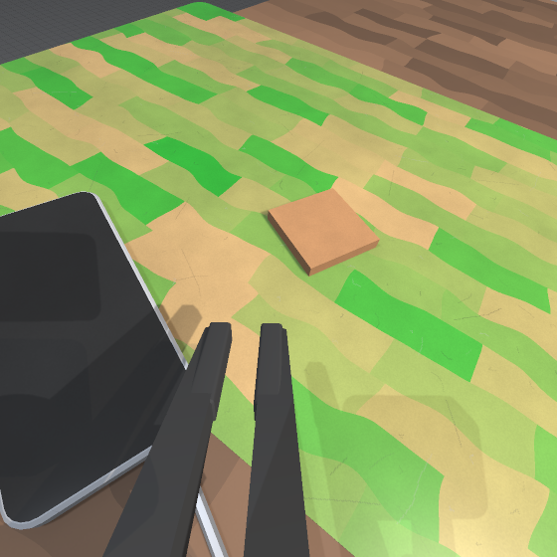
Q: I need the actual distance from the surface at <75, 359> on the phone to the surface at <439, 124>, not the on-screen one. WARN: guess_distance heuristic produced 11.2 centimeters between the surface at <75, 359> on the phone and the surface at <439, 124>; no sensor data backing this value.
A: Roughly 32.3 centimeters.
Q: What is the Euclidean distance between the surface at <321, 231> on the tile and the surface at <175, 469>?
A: Roughly 15.7 centimeters.
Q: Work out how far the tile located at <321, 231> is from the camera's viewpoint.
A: Roughly 19.6 centimeters.
